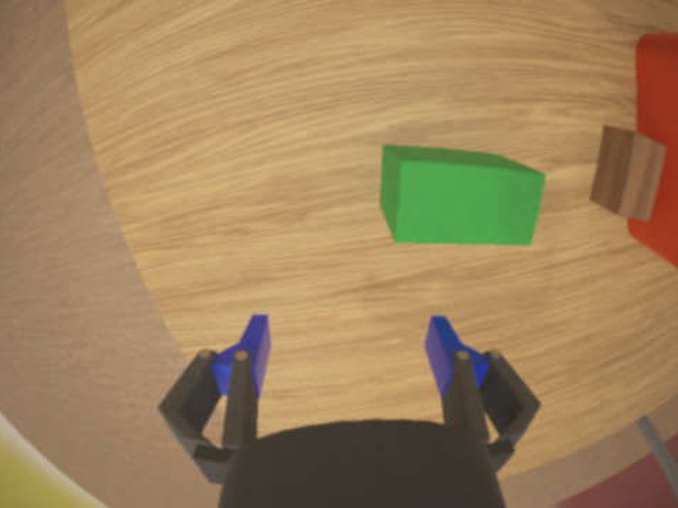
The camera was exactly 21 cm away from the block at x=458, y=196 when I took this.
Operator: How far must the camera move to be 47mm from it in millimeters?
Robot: 163mm
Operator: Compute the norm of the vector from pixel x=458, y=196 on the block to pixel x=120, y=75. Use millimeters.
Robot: 336mm
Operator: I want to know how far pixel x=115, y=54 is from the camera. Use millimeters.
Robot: 225mm
